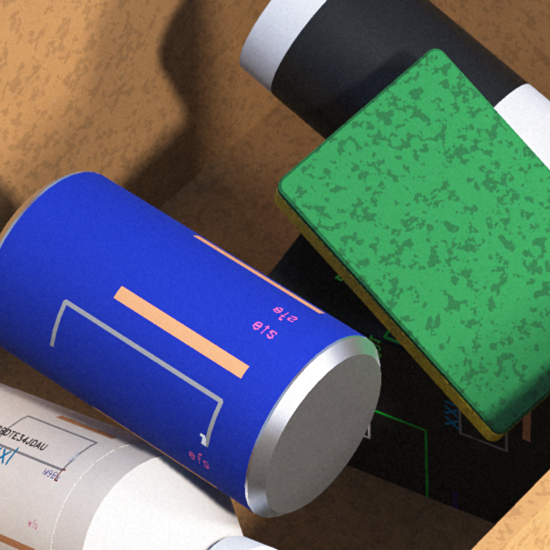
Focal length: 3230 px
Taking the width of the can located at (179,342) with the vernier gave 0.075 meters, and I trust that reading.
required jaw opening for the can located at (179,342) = 0.075 meters
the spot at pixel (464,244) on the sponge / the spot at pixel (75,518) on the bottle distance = 0.183 meters
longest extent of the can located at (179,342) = 0.155 meters
